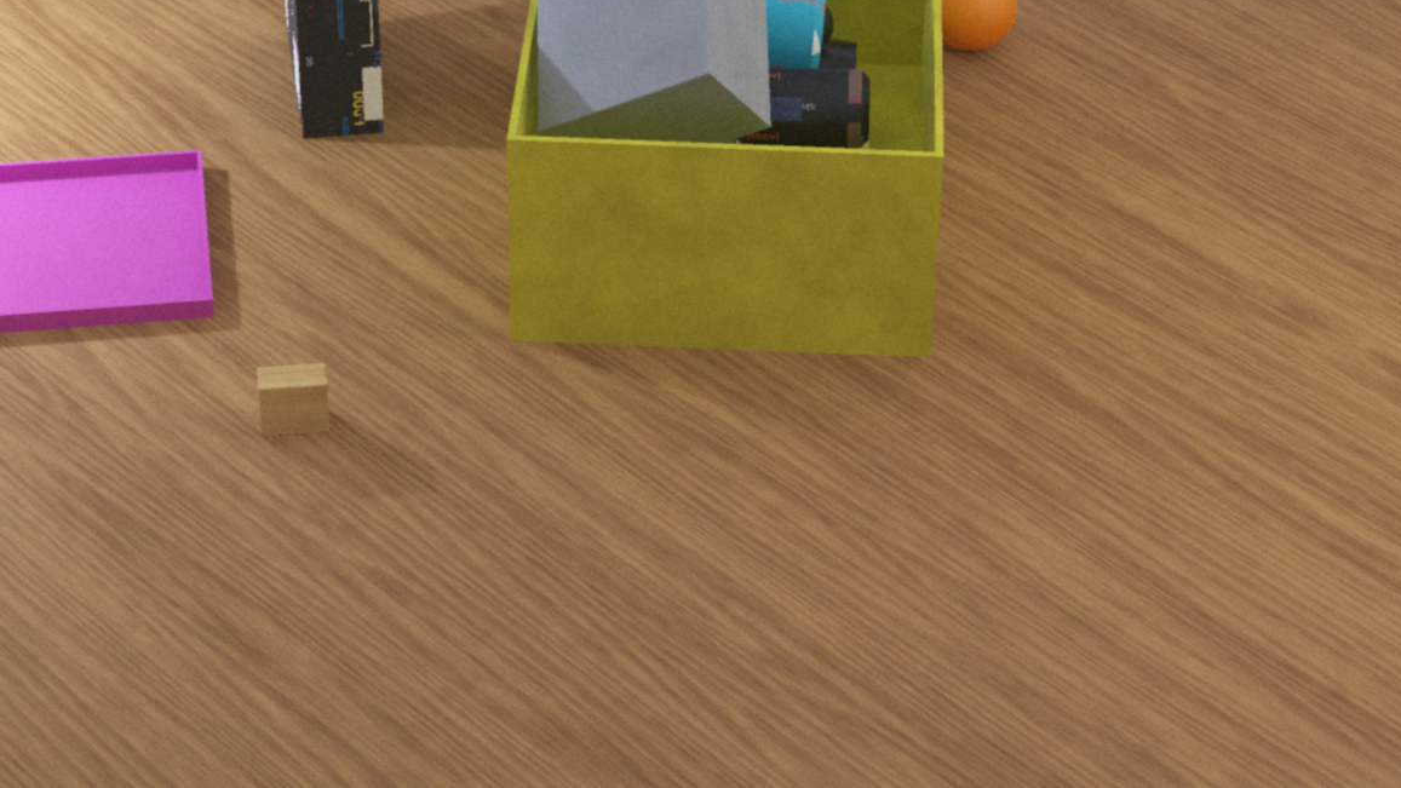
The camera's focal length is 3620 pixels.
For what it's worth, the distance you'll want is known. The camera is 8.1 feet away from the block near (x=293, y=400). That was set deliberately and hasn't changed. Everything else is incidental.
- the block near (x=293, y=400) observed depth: 8.1 feet
